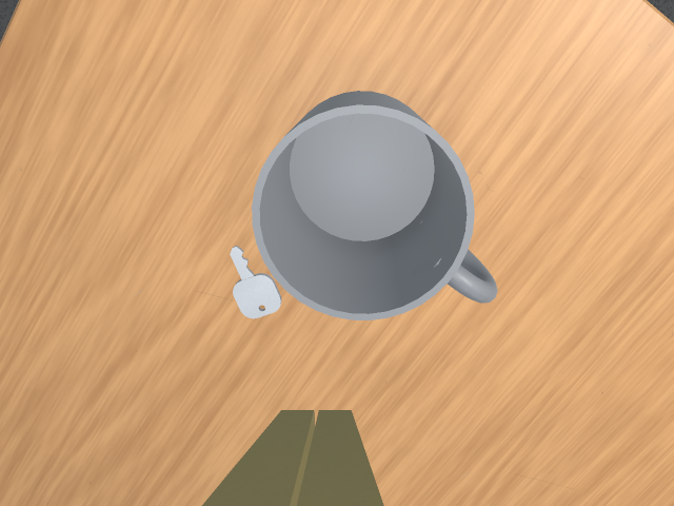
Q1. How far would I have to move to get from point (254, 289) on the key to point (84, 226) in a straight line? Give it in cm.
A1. 10cm

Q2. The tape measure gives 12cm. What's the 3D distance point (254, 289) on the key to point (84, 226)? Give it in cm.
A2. It's 12cm.

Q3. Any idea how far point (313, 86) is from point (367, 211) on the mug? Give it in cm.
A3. It comes to 9cm.

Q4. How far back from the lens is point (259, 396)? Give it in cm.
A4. 43cm from the camera.

